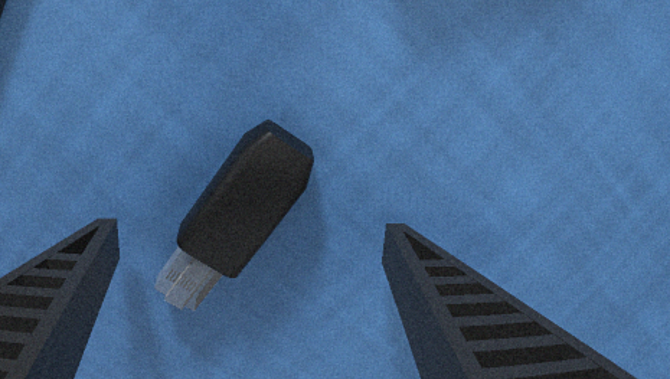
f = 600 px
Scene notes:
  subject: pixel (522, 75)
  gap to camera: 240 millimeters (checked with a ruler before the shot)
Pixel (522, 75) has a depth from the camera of 240 millimeters.
